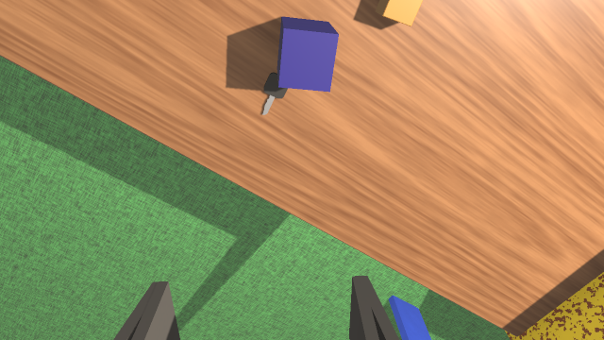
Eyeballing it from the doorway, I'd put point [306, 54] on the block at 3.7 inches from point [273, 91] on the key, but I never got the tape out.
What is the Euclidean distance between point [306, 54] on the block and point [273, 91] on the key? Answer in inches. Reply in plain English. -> Measured point to point, point [306, 54] on the block and point [273, 91] on the key are 3.1 inches apart.
